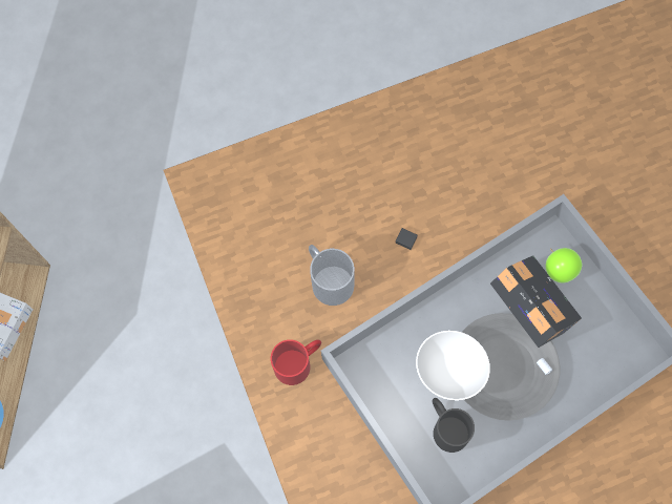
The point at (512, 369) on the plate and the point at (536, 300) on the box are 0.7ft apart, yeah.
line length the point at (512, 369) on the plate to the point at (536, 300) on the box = 0.7ft
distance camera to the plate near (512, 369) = 8.7ft
